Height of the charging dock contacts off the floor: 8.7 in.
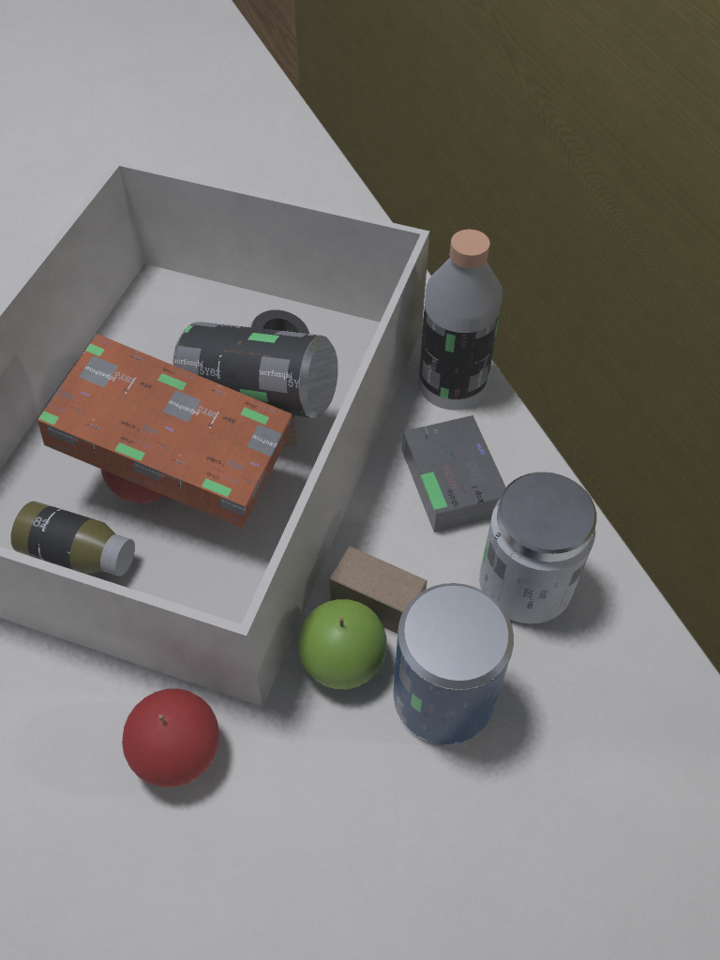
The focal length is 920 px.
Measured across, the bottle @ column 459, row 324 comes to 2.4 in.
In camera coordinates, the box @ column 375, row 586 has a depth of 26.8 in.
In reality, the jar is 2.7 in wide.
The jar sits 24.4 in from the camera.
